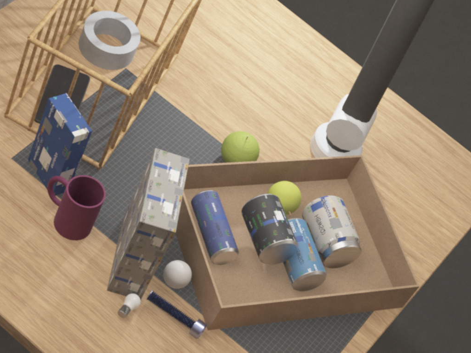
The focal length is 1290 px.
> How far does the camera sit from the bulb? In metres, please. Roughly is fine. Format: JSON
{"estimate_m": 2.2}
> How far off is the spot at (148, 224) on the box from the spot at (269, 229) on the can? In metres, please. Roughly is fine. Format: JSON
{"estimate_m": 0.3}
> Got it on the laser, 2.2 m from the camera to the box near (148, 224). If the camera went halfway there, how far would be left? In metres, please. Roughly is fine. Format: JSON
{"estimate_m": 1.1}
